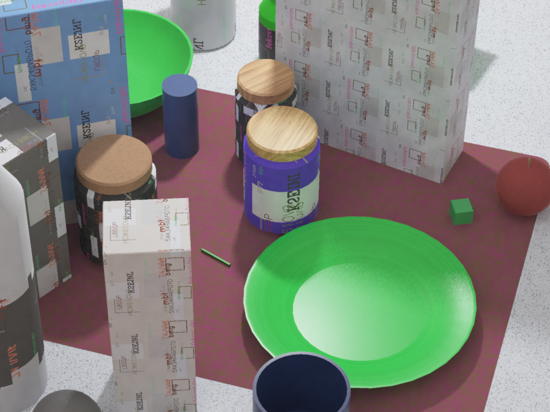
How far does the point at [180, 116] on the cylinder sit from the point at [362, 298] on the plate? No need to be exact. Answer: It comes to 28 cm.
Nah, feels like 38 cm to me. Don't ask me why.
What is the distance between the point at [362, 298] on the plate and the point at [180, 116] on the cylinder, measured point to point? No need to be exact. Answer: That's roughly 28 cm.
